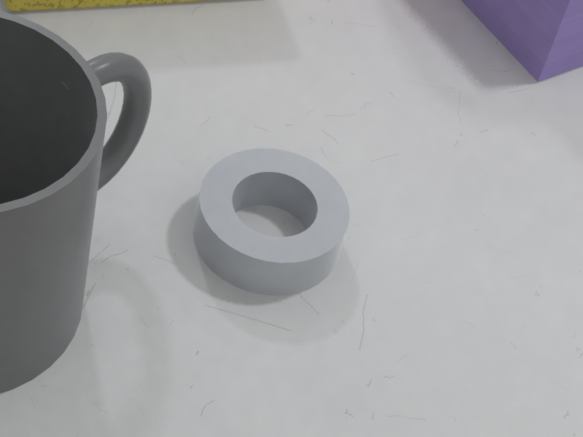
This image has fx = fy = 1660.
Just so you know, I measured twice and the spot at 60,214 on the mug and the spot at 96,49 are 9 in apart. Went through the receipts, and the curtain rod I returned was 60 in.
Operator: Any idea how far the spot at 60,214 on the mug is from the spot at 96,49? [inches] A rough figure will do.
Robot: 9
